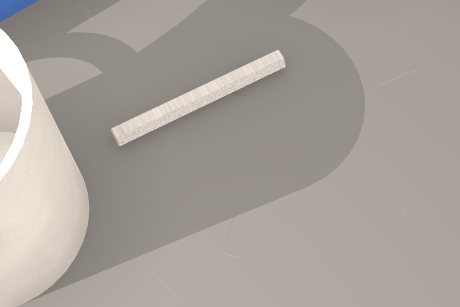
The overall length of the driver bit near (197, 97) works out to 7.9 cm.
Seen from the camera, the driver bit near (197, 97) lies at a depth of 28.9 cm.
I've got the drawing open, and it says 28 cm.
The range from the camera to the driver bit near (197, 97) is 28 cm.
